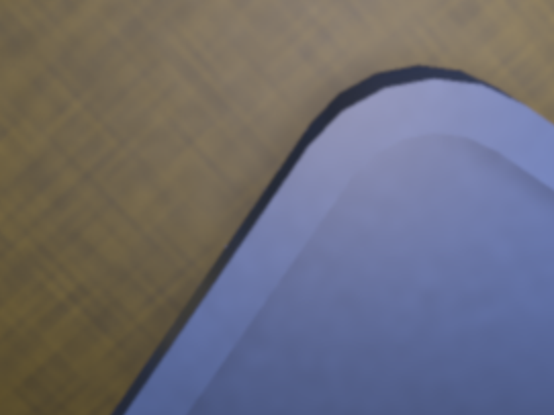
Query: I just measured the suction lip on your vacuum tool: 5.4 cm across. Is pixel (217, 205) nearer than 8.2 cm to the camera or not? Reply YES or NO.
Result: NO
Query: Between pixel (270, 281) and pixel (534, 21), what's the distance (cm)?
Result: Approximately 3.9 cm.
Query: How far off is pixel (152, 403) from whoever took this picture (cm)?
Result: I'd say 9.3 cm.
